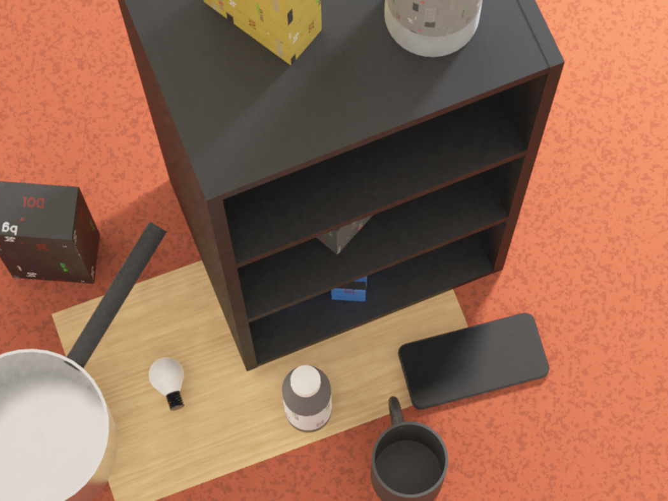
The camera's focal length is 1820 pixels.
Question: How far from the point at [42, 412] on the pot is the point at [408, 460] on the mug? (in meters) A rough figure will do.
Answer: My estimate is 0.4 metres.

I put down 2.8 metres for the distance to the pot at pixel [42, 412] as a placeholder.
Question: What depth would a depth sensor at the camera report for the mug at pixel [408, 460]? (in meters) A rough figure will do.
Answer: 1.9 metres.

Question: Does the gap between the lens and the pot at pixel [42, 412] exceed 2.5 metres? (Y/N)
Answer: N

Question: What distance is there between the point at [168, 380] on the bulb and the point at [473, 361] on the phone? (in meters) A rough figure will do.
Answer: Around 0.3 metres.

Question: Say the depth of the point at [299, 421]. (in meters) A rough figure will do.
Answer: Estimated at 1.9 metres.

